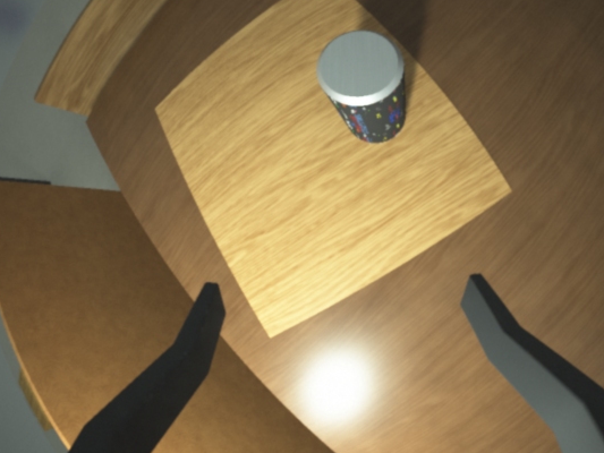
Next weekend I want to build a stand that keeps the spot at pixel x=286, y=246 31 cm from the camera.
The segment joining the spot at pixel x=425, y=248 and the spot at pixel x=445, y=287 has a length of 4.7 cm.
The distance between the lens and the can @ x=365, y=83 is 19.7 cm.
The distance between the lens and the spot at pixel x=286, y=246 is 35 cm.
